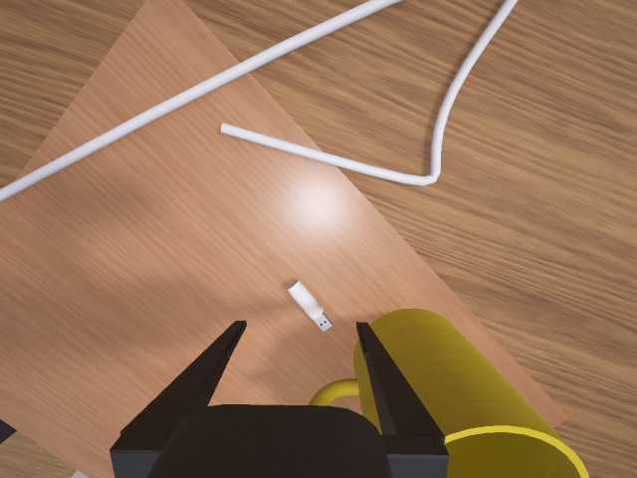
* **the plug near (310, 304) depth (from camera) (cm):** 16.7
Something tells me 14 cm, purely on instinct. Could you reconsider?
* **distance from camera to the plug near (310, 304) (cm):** 16.7
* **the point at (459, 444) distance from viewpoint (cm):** 15.7
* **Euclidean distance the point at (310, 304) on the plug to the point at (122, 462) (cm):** 11.3
